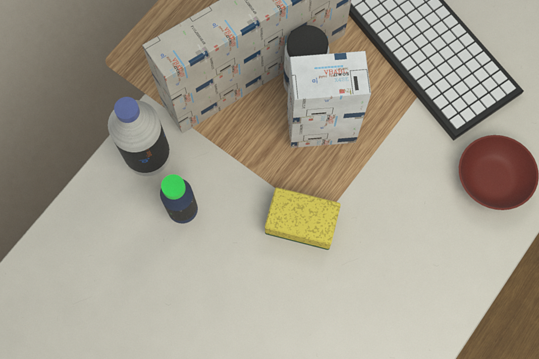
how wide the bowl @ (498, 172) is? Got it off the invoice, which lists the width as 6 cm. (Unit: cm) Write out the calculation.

Actual span = 6.0 cm (given)
Answer: 6.0 cm
